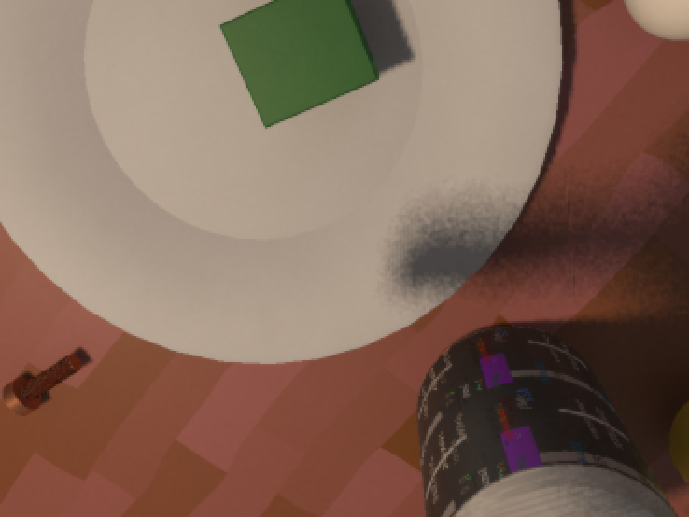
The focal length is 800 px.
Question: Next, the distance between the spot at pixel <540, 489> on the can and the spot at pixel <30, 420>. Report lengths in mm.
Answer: roughly 226 mm

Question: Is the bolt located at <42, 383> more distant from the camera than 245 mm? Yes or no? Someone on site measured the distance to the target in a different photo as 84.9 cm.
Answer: Yes.

